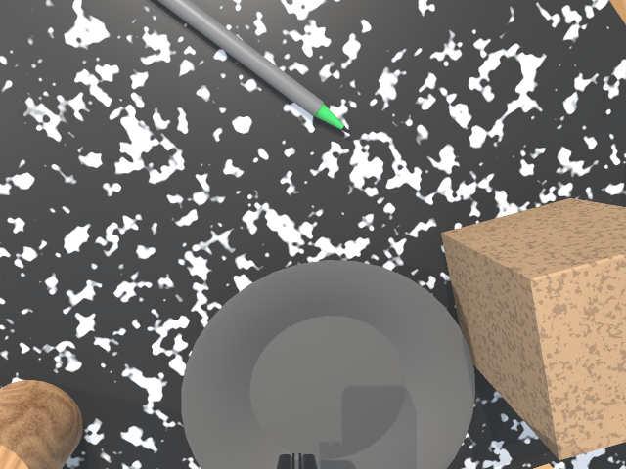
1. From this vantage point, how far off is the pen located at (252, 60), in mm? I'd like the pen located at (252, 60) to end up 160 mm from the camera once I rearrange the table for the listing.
Close to 201 mm.
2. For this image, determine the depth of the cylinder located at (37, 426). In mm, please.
The depth is 206 mm.
